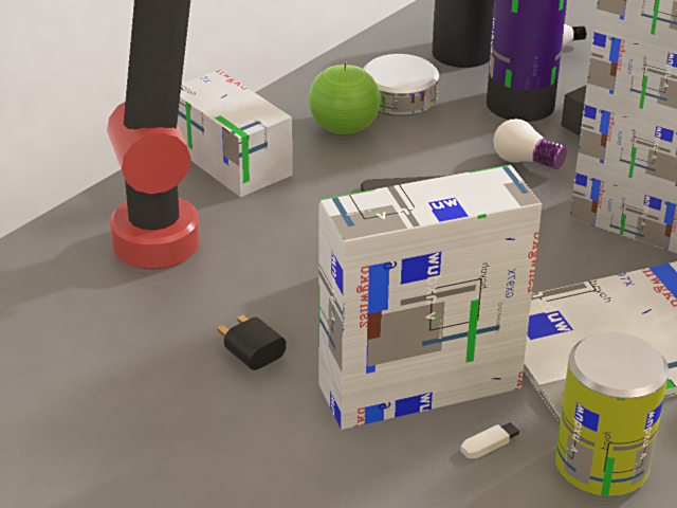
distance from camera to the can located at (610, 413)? approximately 105.7 cm
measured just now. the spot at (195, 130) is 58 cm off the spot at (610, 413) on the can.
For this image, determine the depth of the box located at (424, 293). approximately 110.5 cm
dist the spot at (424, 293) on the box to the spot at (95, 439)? approximately 28.9 cm
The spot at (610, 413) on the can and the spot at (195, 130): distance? 58 cm
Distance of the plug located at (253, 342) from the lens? approximately 121.2 cm
